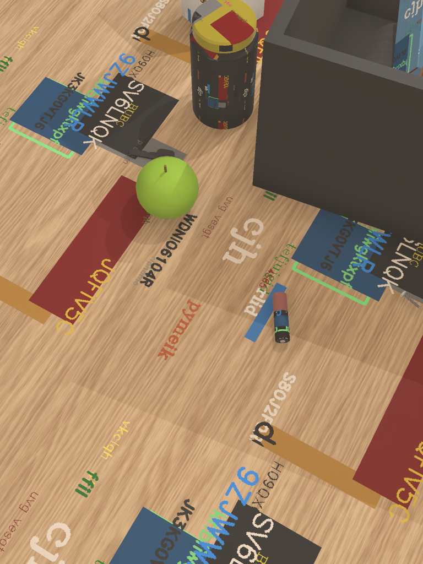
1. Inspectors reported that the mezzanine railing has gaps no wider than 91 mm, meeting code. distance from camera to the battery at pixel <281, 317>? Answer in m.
0.764 m
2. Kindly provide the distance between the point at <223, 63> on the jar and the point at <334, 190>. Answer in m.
0.17 m
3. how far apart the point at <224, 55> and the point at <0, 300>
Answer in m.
0.334 m
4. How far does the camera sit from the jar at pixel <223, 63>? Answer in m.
0.777 m
